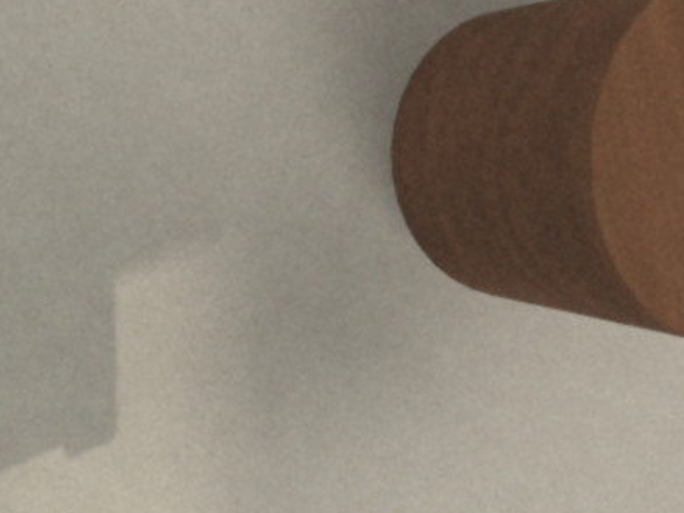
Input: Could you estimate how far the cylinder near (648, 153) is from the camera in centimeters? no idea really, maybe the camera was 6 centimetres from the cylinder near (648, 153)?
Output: about 12.2 cm
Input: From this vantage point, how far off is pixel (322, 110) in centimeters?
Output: about 15.8 cm
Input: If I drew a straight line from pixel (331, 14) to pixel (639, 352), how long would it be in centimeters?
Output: about 7.5 cm
